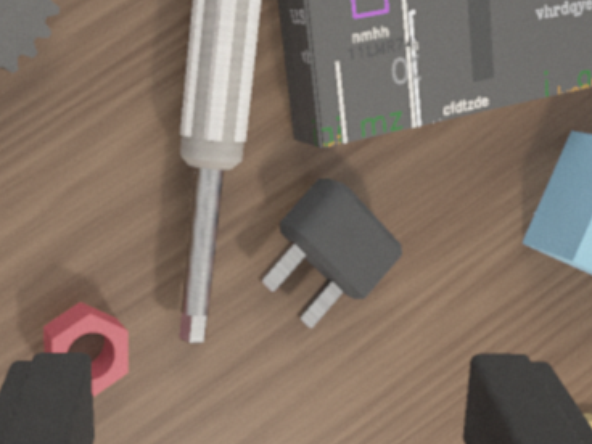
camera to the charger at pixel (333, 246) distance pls 339 mm
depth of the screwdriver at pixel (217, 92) 307 mm
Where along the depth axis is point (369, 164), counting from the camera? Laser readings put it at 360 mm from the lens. 360 mm
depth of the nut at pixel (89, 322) 310 mm
